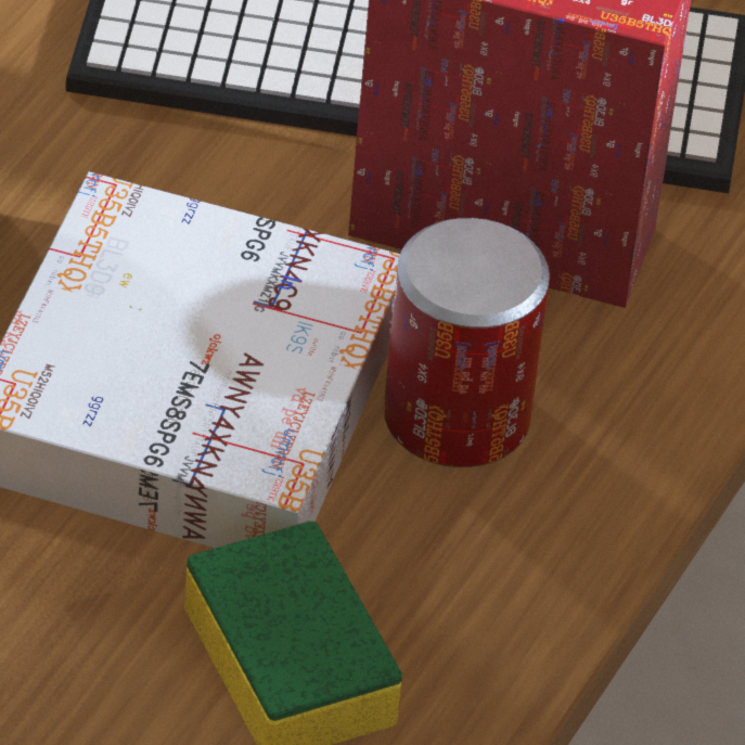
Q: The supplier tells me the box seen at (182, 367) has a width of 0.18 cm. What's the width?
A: I think there's been a mix-up: it looks like 0.18 m, not 0.18 cm.
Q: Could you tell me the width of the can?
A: About 0.07 m.
